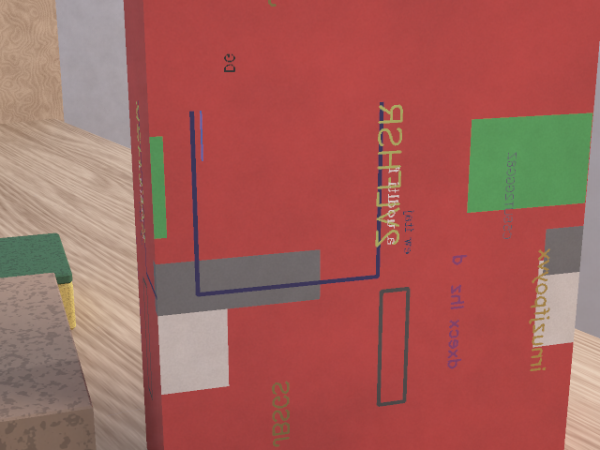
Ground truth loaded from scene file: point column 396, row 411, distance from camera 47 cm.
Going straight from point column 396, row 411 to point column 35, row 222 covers 58 cm.
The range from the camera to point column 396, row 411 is 47 cm.
